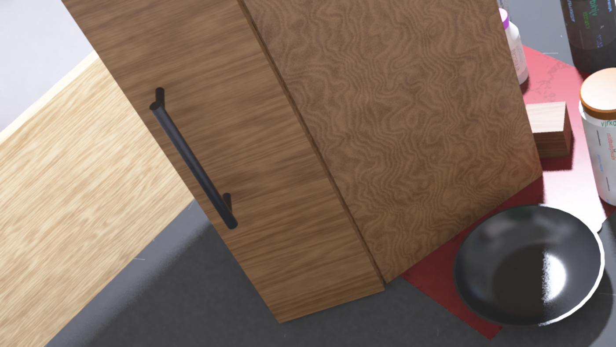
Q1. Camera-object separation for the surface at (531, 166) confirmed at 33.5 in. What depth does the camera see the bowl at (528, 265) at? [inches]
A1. 31.7

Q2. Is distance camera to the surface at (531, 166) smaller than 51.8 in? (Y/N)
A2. Y

